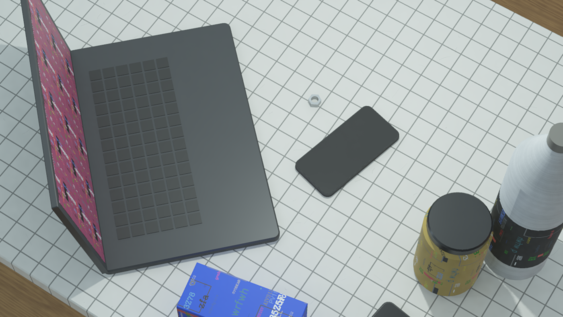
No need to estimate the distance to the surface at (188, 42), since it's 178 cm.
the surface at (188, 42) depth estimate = 178 cm
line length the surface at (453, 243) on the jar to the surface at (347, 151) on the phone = 27 cm
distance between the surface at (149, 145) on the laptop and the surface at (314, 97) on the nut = 24 cm
